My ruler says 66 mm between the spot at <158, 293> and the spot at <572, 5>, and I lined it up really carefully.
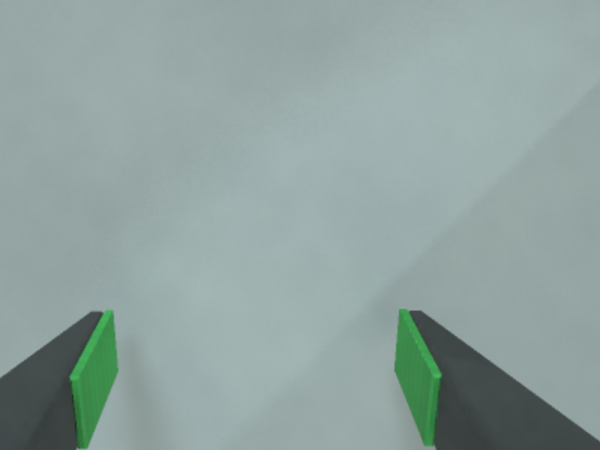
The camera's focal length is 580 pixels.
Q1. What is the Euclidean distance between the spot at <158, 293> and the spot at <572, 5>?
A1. 66 mm

